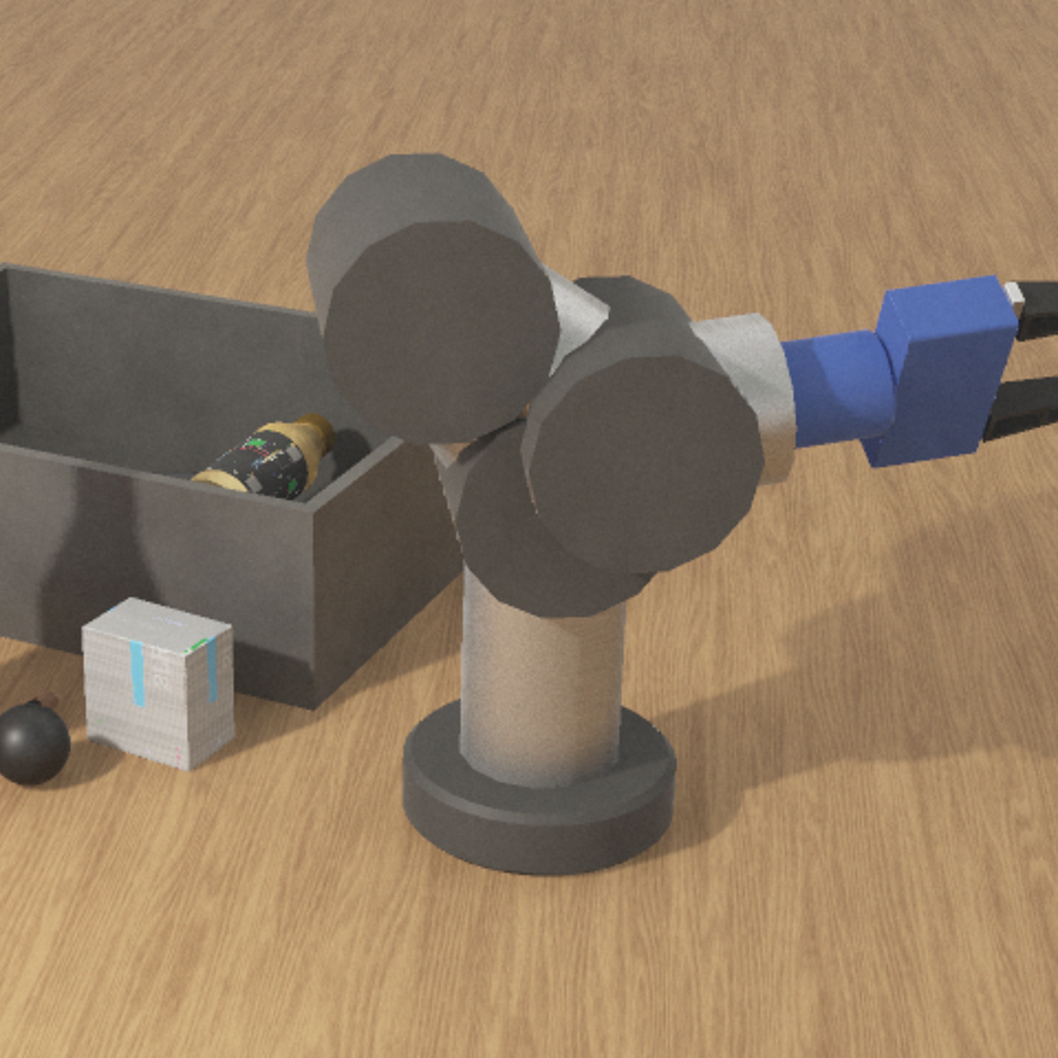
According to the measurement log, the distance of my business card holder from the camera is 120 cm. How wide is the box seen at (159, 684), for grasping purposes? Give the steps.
Depth ≈ 124.9 cm
Opposite edges: (84, 684), (232, 684)
Size in pixels = 232 - 84 = 148 px
Focal length ≈ 2340 px
Actual size = depth · size in pixels / focal length = 124.9 · 148 / 2340 = 7.9 cm
